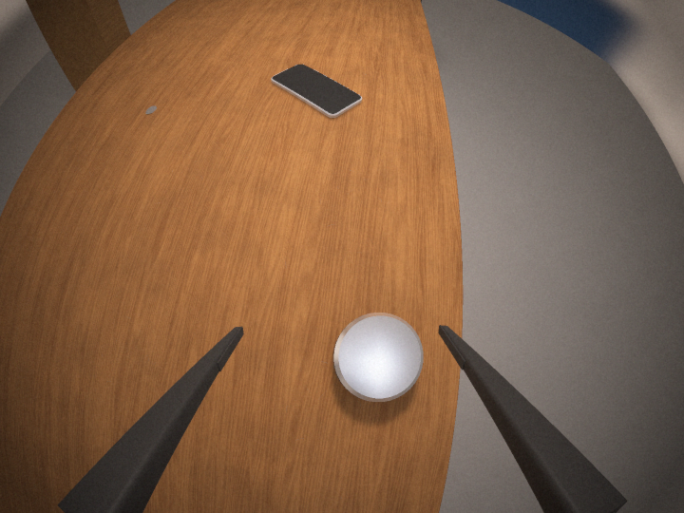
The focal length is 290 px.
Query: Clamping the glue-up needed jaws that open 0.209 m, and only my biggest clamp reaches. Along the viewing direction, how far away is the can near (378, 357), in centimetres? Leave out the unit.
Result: 24.8
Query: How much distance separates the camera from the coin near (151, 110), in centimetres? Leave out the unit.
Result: 38.7
